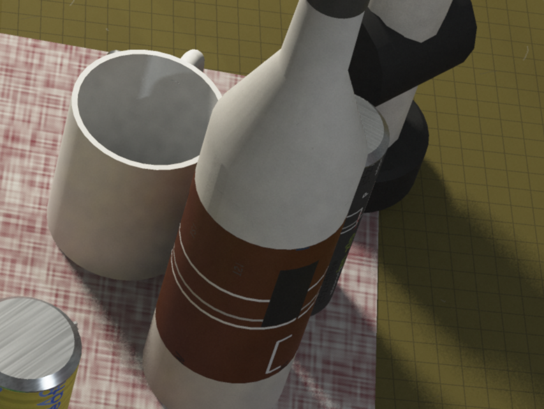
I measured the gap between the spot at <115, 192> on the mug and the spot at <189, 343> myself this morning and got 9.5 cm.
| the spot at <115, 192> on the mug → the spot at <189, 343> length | 9.5 cm. |
